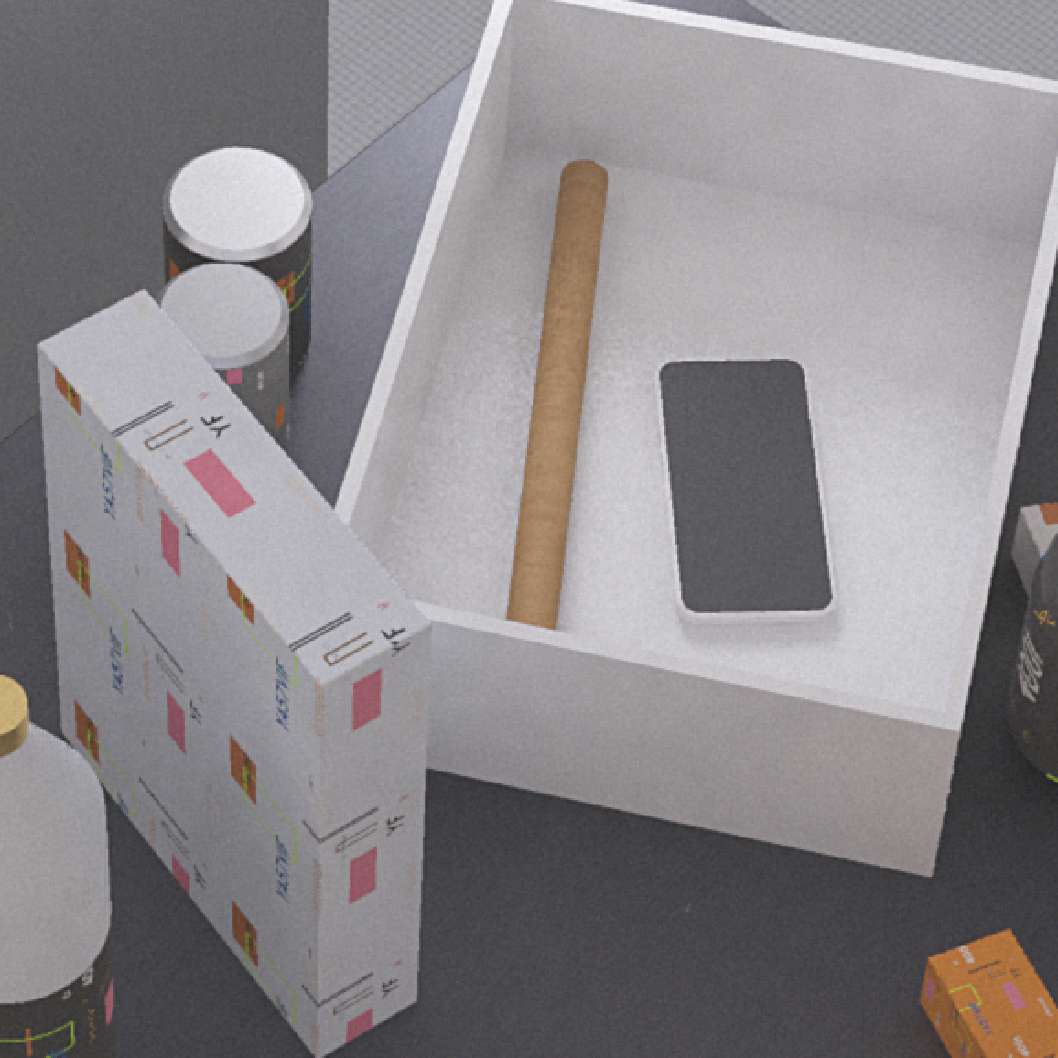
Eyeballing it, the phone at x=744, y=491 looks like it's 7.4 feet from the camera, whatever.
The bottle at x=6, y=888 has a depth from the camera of 6.3 feet.
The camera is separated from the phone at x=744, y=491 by 7.7 feet.
